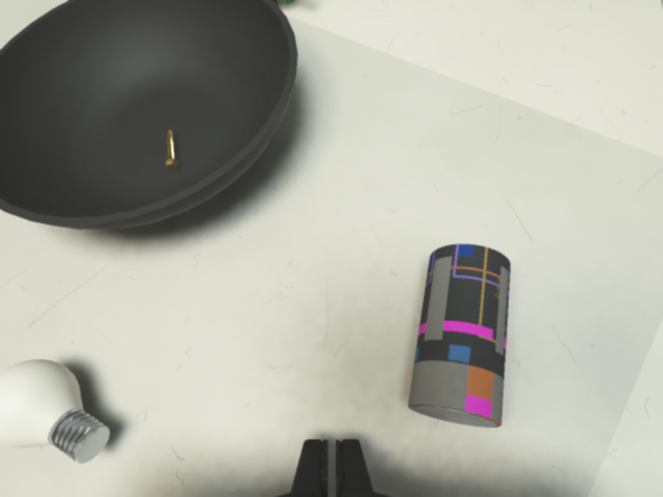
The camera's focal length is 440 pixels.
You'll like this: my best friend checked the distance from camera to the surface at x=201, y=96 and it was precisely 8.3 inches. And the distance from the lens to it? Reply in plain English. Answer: Depth: 8.3 inches.
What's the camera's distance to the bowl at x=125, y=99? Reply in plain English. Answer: Depth: 8.5 inches.
